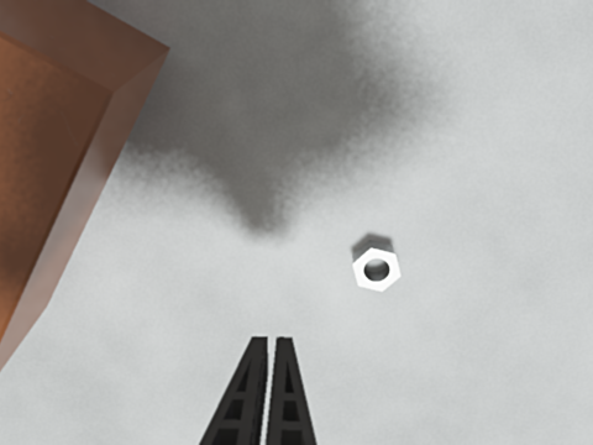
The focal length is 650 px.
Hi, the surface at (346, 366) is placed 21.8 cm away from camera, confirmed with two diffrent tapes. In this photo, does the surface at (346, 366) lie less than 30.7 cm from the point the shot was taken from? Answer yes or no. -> Yes
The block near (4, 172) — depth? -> 13.3 cm
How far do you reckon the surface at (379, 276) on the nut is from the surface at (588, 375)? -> 8.2 cm
